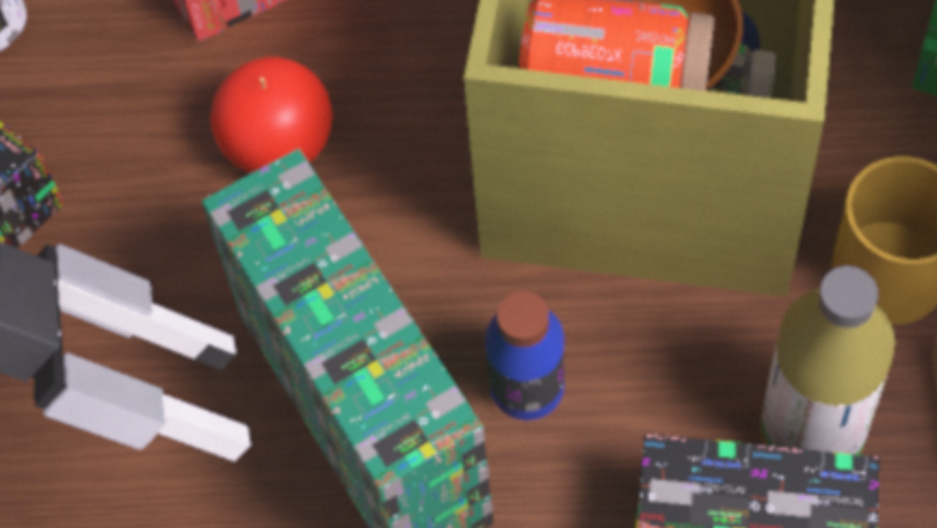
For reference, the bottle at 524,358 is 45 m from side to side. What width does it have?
It looks closer to 45 millimetres, so I'd double-check that 45 m.
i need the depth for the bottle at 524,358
1116 millimetres
